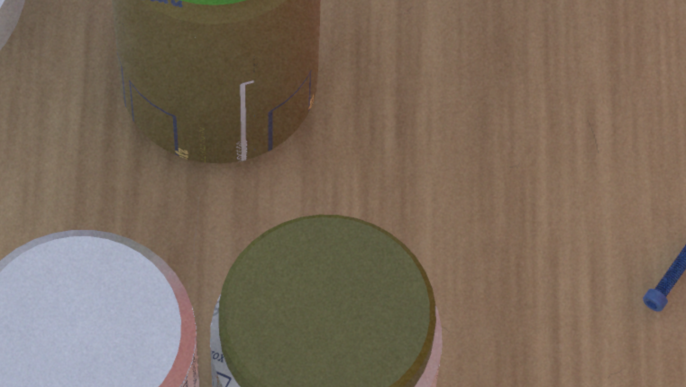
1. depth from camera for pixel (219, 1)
Estimated at 82.9 cm.
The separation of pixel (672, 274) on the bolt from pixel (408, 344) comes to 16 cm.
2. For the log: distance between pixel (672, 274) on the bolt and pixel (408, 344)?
It comes to 16 cm.
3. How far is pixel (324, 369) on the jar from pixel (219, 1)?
I get 13.3 cm.
